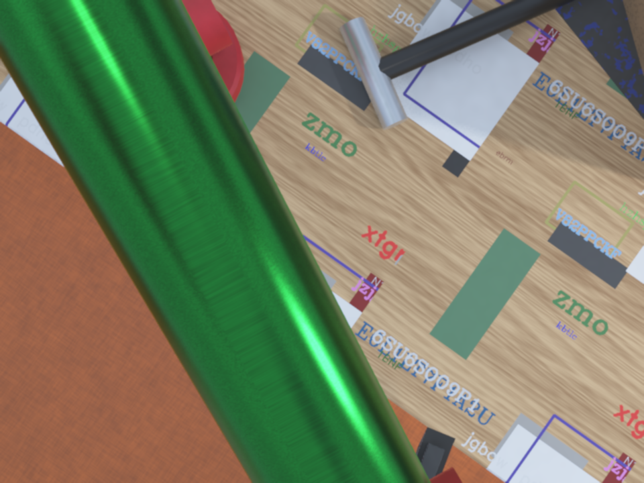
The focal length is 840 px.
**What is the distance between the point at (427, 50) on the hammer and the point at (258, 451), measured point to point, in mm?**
Roughly 549 millimeters.

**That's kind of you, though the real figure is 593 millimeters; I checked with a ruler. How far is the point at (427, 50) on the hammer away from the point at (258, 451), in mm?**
593 millimeters.

